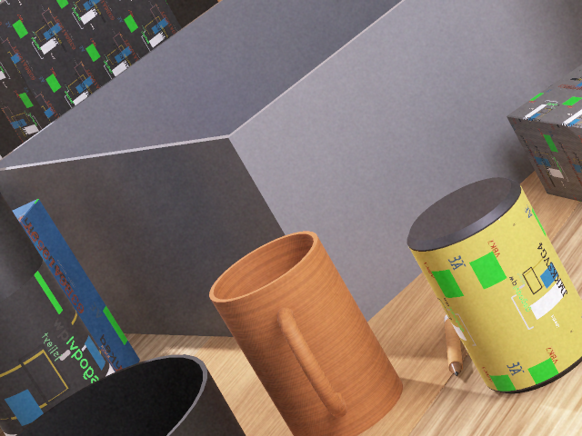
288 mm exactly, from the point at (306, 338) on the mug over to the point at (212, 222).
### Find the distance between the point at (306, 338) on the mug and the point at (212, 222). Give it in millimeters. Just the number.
288

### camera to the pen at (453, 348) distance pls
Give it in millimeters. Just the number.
1417

